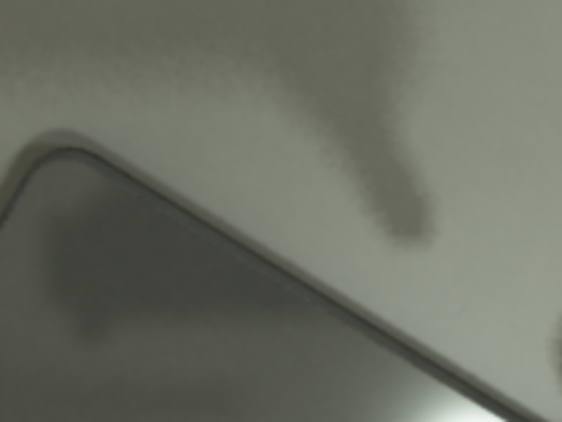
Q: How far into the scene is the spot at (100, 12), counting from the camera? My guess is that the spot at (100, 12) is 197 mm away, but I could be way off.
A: 205 mm
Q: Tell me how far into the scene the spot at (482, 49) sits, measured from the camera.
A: 209 mm
